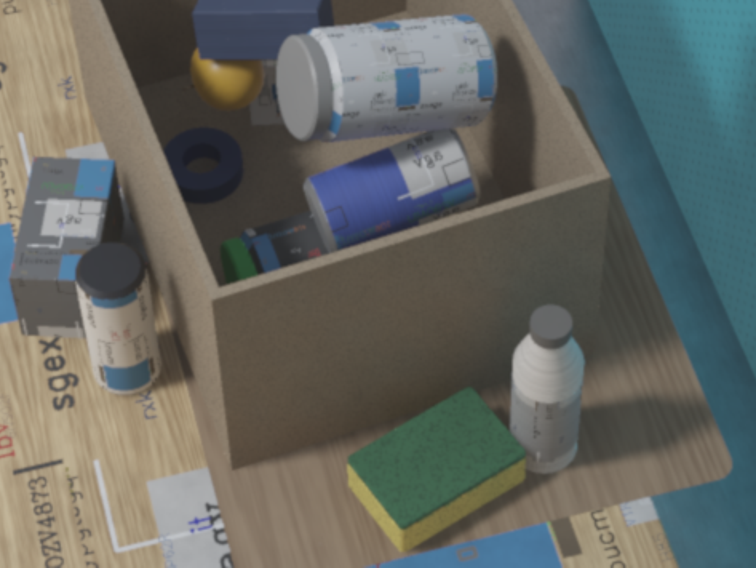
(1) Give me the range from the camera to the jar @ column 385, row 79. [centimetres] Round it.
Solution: 176 centimeters.
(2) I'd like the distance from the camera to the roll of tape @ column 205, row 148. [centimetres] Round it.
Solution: 202 centimeters.
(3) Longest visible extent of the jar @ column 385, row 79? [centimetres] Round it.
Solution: 16 centimeters.
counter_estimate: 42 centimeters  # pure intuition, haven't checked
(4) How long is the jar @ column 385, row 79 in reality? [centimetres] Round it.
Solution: 16 centimeters.
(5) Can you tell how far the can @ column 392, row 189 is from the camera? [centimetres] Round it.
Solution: 182 centimeters.
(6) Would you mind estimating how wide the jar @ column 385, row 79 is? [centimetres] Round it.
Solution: 8 centimeters.
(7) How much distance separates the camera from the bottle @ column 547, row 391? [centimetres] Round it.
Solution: 175 centimeters.
